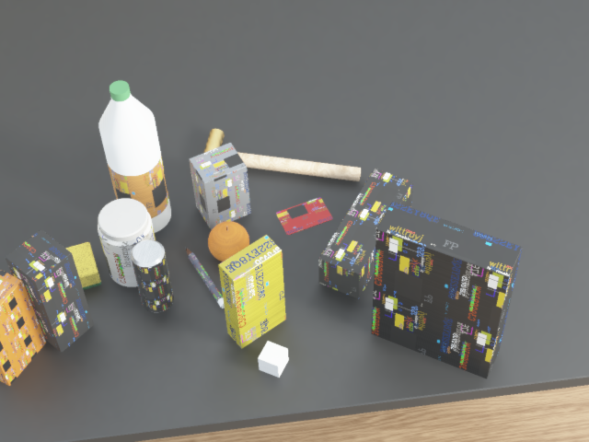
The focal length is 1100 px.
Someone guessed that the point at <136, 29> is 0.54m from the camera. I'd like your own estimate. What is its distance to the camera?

2.22m

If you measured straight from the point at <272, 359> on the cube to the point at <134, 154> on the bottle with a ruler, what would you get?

0.39m

